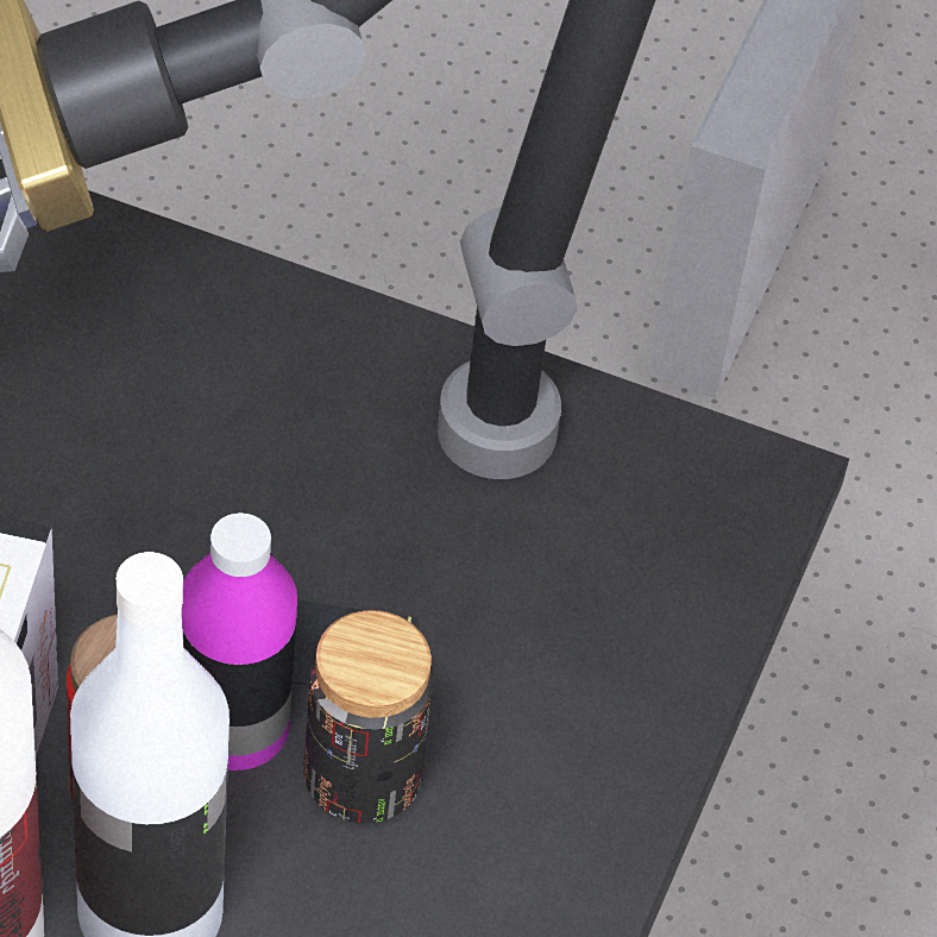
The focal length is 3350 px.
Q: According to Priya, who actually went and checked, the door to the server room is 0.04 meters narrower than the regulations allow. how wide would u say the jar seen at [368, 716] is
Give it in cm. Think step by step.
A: Depth ~ 171.3 cm
Edges: (309, 710), (428, 722)
Apparent span = sqrt((428 - 309)**2 + (722 - 710)**2) = 120 px
Physical span = depth * apparent span / focal length = 171.3 * 120 / 3350 = 6.1 cm
